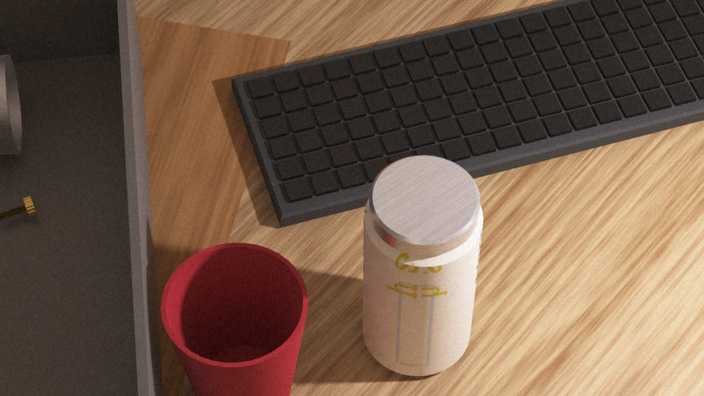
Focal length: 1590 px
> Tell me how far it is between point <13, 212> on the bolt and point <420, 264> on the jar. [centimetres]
About 31.9cm.
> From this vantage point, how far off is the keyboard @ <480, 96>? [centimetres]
About 113.5cm.
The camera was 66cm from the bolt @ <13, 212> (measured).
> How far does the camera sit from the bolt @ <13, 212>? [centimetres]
66cm.
